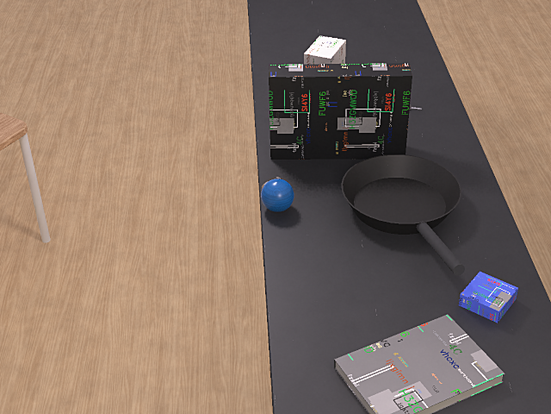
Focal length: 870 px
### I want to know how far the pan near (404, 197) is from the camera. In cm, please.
The pan near (404, 197) sits about 178 cm away.

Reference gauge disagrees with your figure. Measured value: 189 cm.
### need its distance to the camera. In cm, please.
That's 189 cm.

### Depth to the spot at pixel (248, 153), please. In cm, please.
That's 359 cm.

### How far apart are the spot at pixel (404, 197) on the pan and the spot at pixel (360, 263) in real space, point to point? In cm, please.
It comes to 24 cm.

